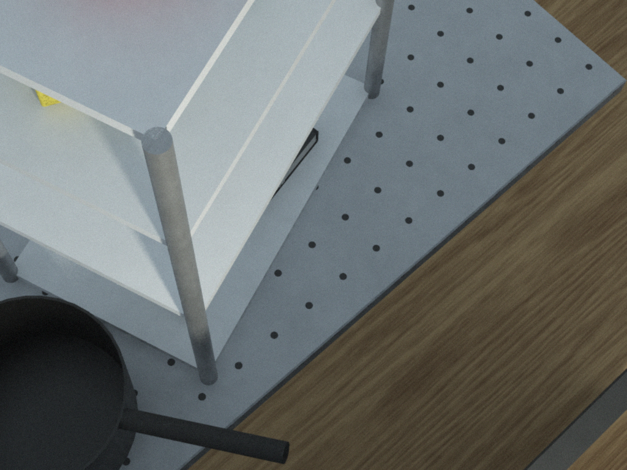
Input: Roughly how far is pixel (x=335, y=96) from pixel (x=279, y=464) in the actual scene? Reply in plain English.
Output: approx 87.9 cm
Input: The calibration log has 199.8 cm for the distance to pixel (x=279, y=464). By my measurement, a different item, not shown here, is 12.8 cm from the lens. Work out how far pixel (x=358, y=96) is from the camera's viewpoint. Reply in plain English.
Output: 134.8 cm.
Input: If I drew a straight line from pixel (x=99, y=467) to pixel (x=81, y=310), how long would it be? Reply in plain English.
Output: It comes to 15.8 cm.
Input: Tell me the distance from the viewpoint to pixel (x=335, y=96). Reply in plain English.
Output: 134.8 cm.
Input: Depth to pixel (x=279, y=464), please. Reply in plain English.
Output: It's 199.8 cm away.
